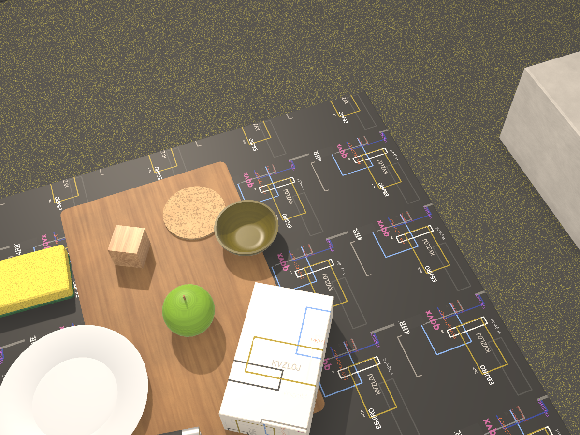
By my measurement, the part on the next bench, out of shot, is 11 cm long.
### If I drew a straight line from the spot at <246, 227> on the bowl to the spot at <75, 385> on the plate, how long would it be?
I'd say 31 cm.

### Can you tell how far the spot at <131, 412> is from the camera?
80.9 cm or so.

